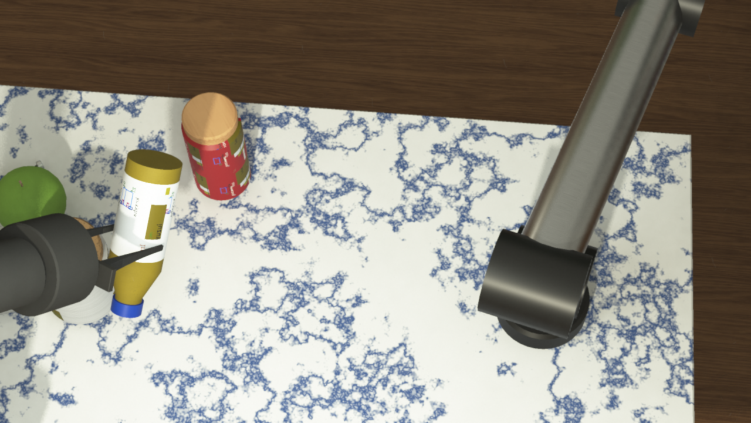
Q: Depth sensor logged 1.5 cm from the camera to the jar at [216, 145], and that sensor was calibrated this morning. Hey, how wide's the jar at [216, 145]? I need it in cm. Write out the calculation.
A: 1.5 cm can't be right, so I'll go by the picture.
Depth ~ 152.4 cm
Endpoints: (187, 152), (244, 140)
Span in pixels = sqrt((244 - 187)**2 + (152 - 140)**2) = 58 px
Focal length ~ 1410 px
True span = depth * span in pixels / focal length = 152.4 * 58 / 1410 = 6.3 cm
